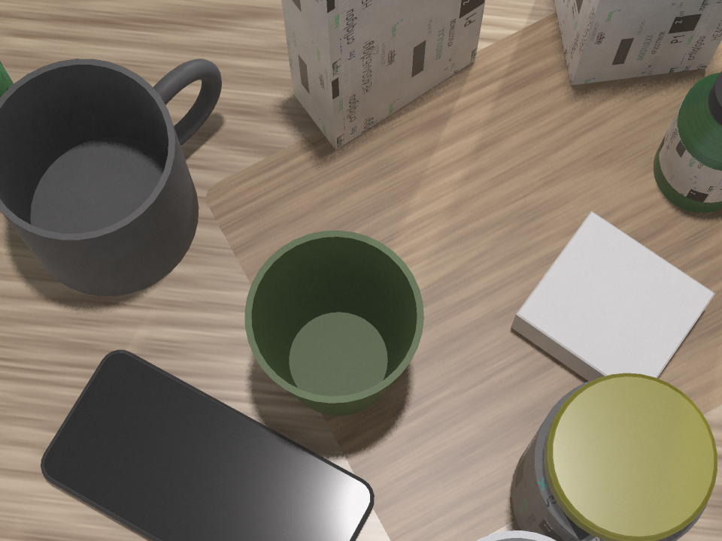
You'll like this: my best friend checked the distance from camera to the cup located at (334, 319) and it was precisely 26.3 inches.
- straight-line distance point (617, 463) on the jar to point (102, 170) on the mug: 12.3 inches.
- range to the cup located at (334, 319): 26.3 inches.
